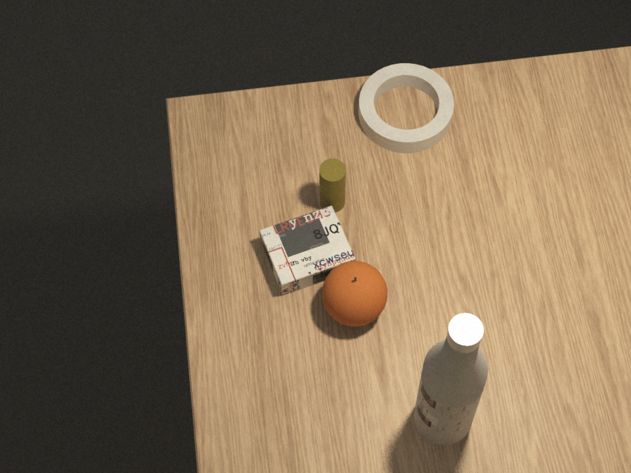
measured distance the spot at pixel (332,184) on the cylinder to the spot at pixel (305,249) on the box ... 7.6cm
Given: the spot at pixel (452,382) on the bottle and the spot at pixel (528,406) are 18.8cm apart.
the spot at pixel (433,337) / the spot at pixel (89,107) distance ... 133.1cm
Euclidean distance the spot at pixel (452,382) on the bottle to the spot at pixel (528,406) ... 18.8cm
